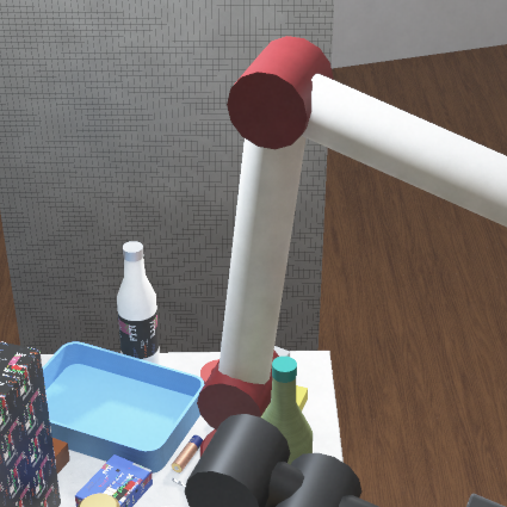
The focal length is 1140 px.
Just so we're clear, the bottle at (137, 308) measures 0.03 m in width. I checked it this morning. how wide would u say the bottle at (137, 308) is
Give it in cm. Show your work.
True span = 3.0 cm (your figure)
Answer: 3.0 cm
